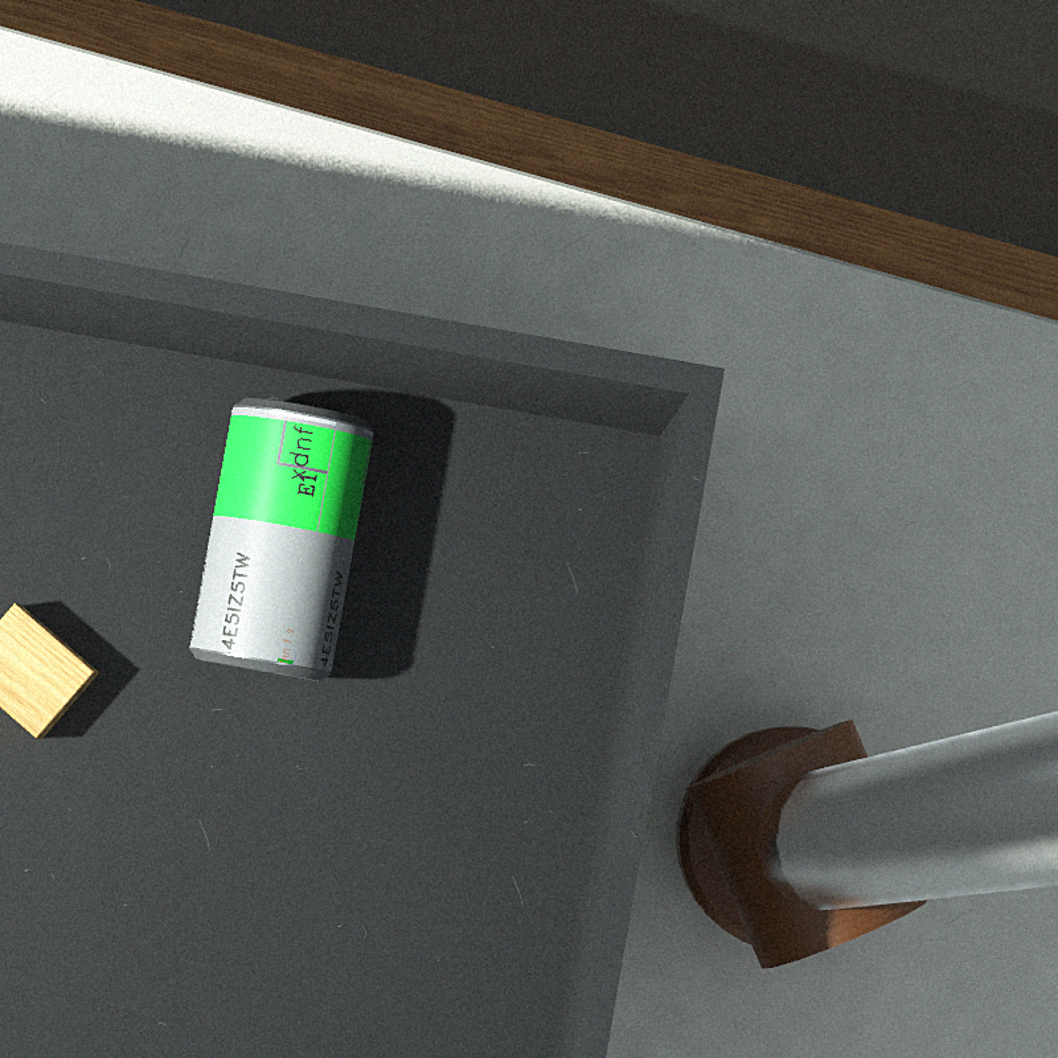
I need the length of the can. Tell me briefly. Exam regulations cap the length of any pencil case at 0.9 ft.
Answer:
It's about 0.4 ft long.
